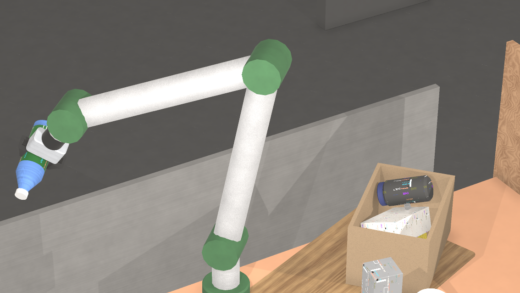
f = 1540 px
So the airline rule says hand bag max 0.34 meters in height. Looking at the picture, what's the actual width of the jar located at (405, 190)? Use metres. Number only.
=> 0.06
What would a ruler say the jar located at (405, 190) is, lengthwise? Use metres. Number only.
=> 0.14
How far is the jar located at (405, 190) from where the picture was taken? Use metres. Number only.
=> 3.86
